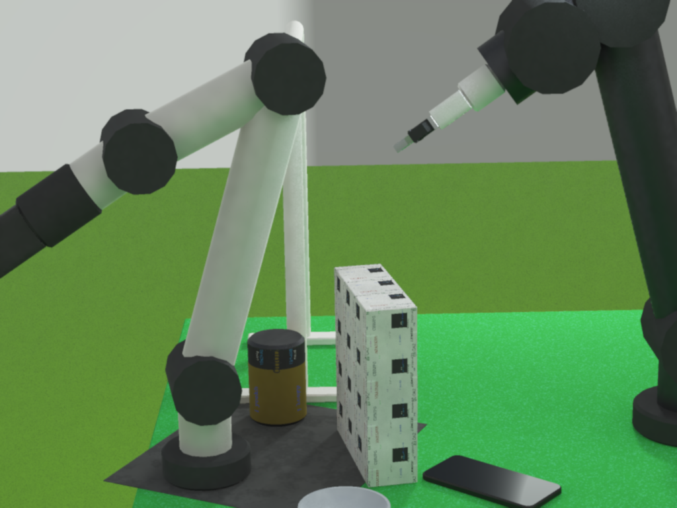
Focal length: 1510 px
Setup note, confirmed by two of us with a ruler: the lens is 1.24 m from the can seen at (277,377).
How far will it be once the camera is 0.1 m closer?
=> 1.14 m
